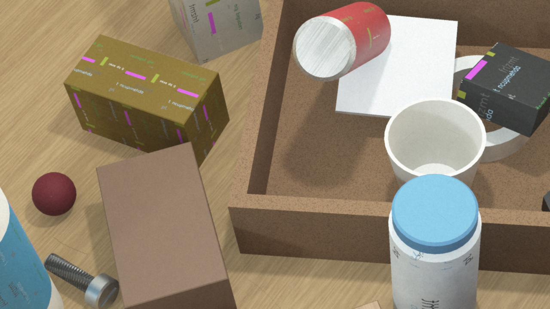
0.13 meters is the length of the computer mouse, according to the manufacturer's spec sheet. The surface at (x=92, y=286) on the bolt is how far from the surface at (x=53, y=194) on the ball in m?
0.102 meters

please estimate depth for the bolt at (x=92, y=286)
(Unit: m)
0.937 meters

